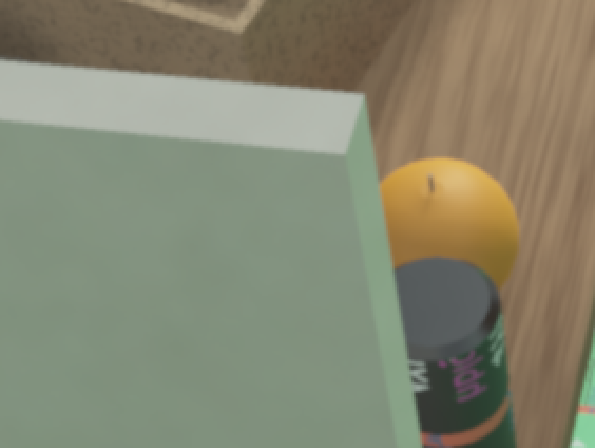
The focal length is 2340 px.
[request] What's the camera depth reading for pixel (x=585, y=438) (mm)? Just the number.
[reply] 1900
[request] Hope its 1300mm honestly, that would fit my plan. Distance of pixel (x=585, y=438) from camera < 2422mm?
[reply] Yes.
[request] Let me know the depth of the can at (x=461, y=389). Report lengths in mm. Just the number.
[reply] 932
